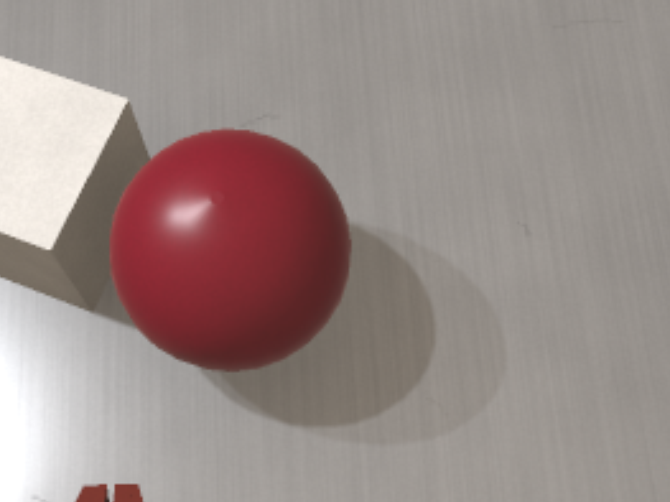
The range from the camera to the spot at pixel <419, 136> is 8.3 in.
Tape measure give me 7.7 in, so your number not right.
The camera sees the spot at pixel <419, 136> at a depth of 7.7 in.
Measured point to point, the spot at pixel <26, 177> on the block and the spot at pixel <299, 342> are 2 in apart.
